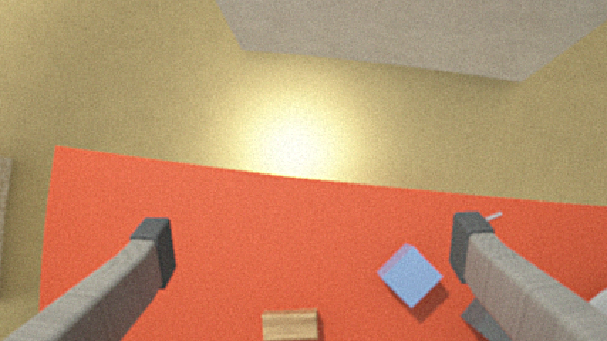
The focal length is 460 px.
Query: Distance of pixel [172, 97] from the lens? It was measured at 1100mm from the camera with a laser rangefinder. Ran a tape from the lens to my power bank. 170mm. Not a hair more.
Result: 1100mm.
